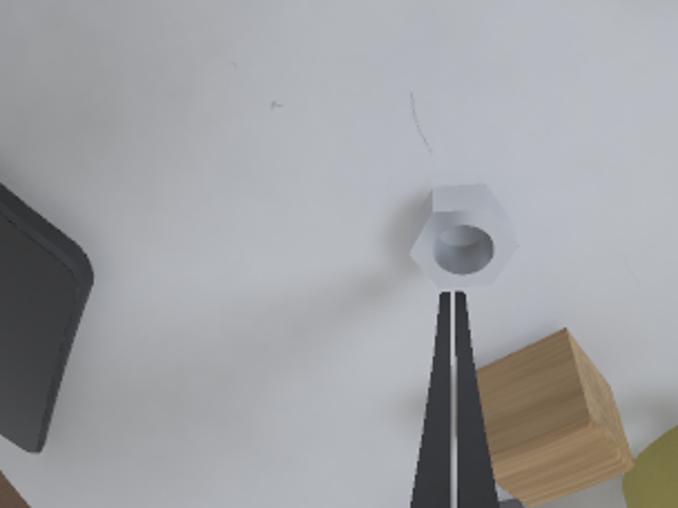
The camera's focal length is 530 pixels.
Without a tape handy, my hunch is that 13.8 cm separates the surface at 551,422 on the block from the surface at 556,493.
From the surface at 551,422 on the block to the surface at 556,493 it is 2.9 cm.
